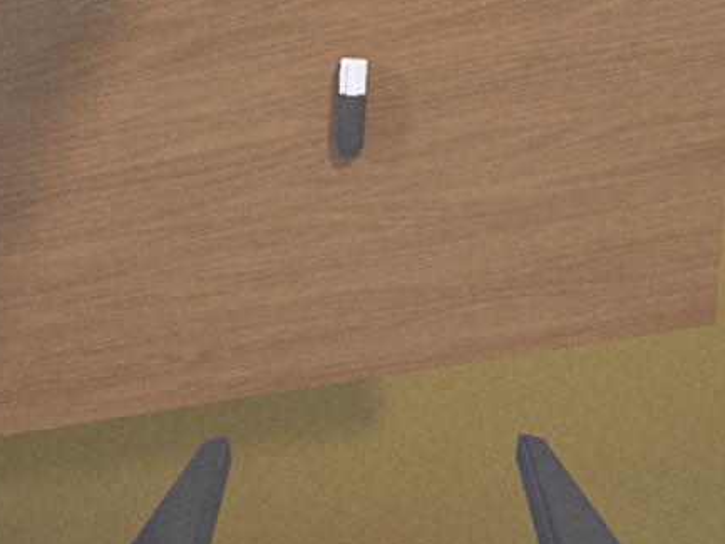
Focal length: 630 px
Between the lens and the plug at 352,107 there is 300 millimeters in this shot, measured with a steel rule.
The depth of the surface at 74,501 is 1367 millimeters.
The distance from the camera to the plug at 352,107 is 300 millimeters.
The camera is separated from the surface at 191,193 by 338 millimeters.
